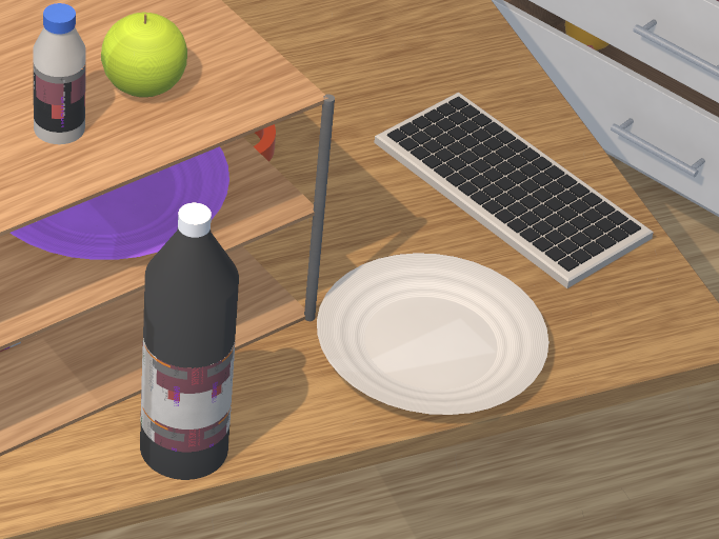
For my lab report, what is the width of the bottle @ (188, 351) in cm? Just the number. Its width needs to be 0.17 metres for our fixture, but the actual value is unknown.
9
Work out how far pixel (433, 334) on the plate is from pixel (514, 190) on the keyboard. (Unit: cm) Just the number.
24
